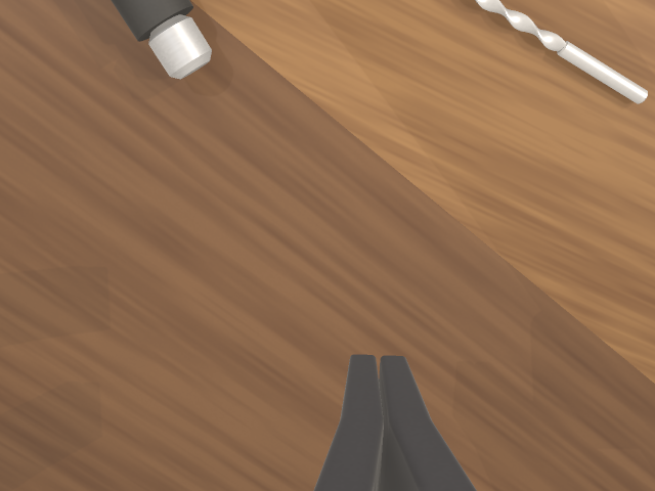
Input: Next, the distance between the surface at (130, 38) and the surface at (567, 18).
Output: 125 mm
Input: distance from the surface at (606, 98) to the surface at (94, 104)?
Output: 152 mm
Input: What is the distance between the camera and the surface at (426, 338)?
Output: 212 mm
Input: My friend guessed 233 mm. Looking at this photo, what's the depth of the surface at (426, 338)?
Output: 212 mm
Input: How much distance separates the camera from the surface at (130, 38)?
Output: 181 mm
